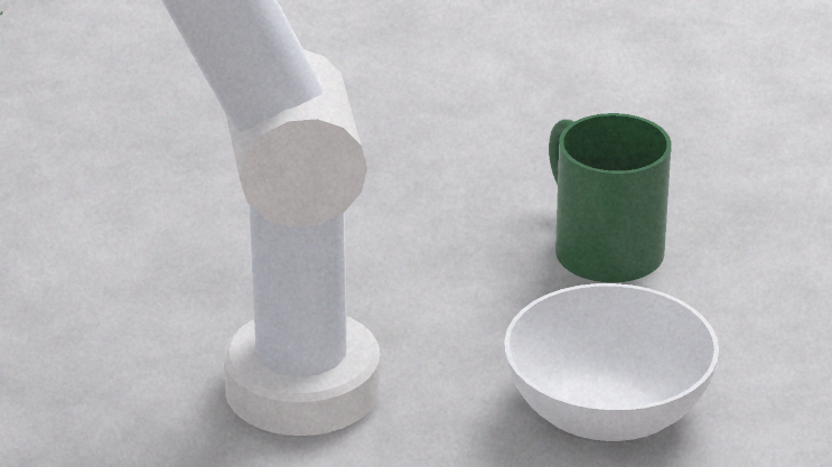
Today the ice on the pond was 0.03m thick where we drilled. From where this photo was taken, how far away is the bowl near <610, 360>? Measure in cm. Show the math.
Real span ≈ 13.2 cm
Edges: (507, 362), (716, 362)
Span in pixels = 716 - 507 = 209 px
Focal length ≈ 2890 px
Distance from the camera = focal length · real span / span in pixels = 2890 · 13.2 / 209 = 182.5 cm
